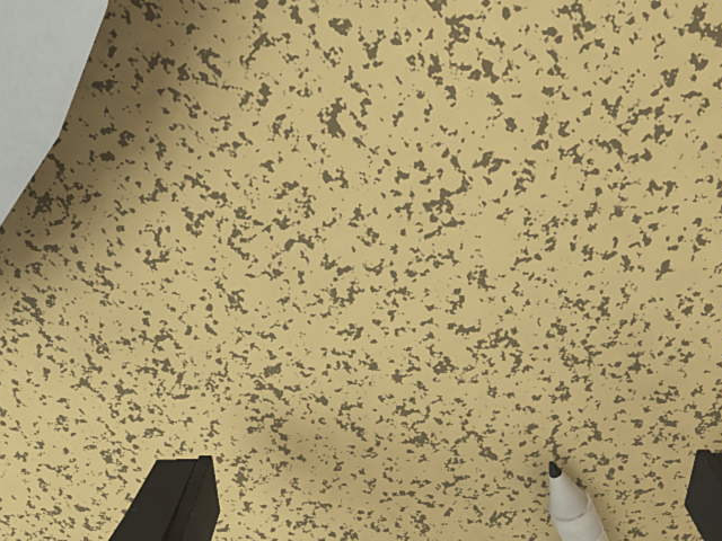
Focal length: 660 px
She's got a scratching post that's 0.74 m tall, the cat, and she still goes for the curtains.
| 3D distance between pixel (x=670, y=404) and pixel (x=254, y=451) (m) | 0.073 |
